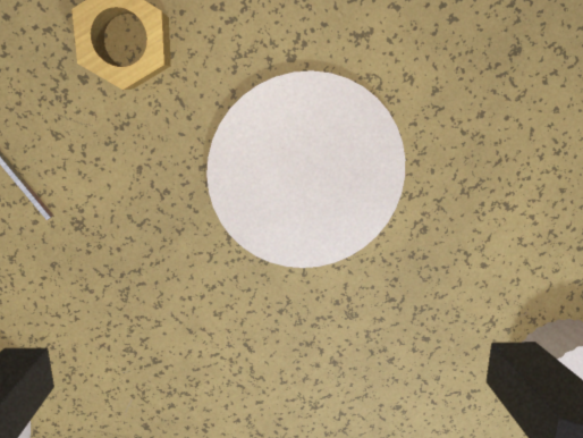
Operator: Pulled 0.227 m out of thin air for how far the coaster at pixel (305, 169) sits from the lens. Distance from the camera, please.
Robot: about 0.197 m
